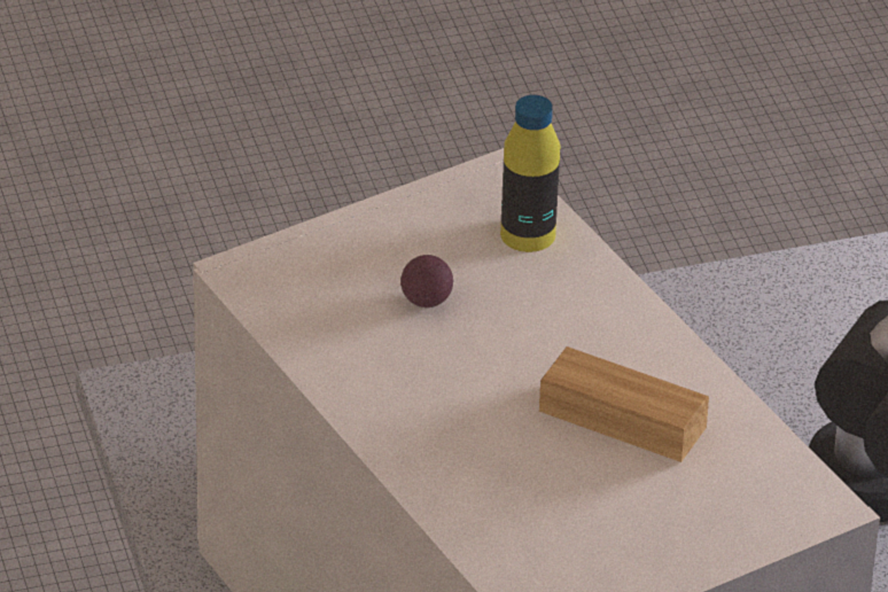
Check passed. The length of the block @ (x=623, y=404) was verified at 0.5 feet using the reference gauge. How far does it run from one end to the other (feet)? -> Along its longest axis, the block @ (x=623, y=404) measures 0.5 feet.
